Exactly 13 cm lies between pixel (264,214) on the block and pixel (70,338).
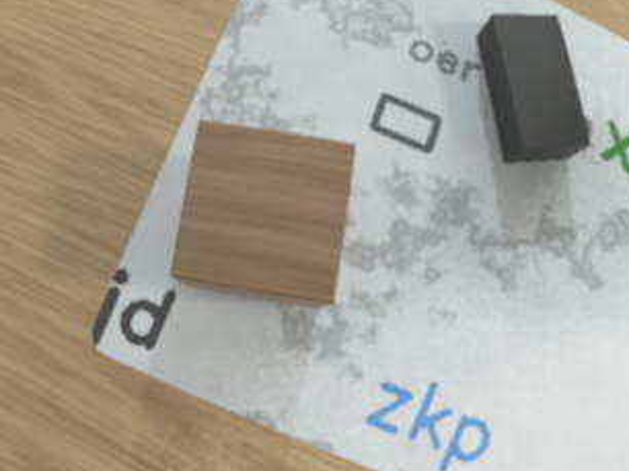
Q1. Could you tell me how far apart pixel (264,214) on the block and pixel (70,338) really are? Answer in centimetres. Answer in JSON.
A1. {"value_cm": 13}

